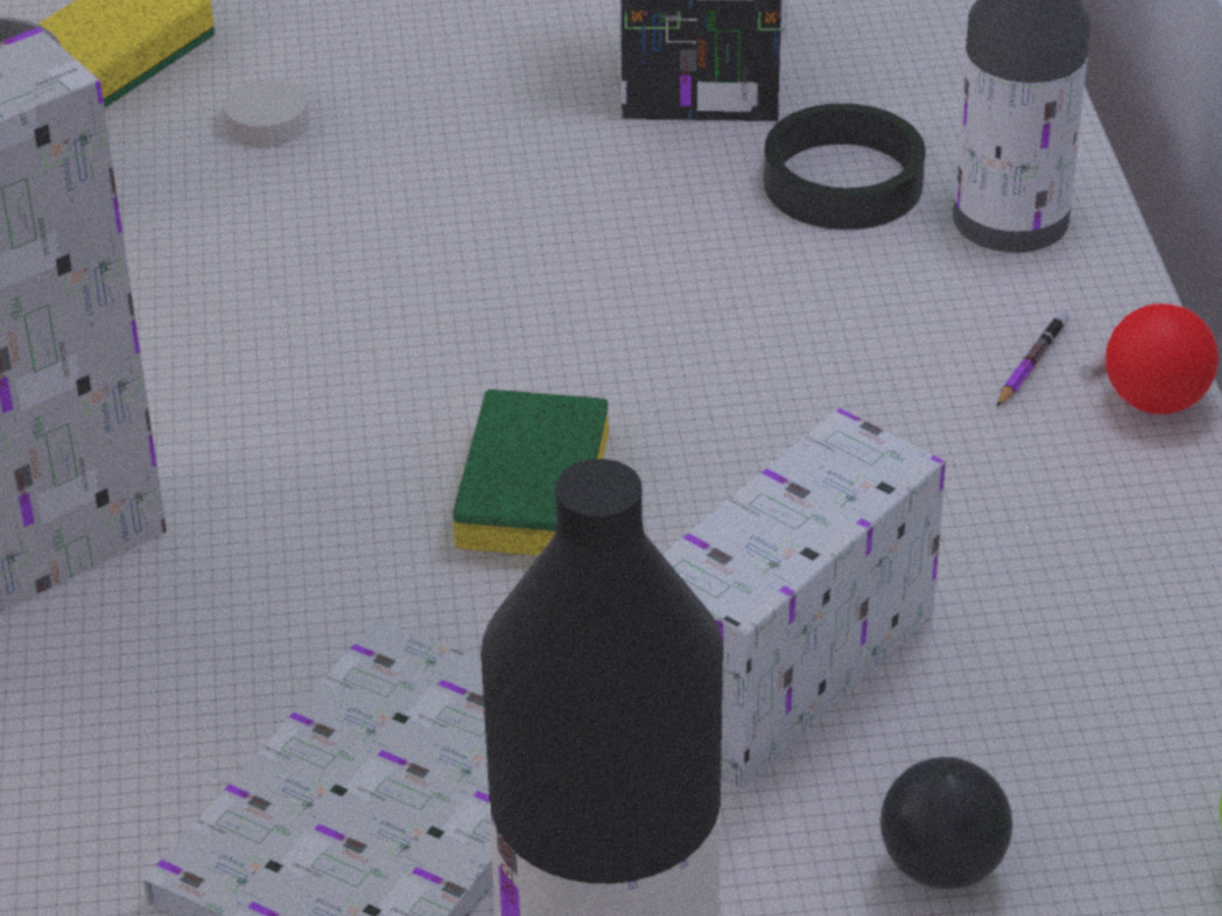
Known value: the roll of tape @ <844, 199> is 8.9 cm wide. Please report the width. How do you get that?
Real size ~ 8.9 cm (given)
No estimate is needed, so the answer is 8.9 cm.
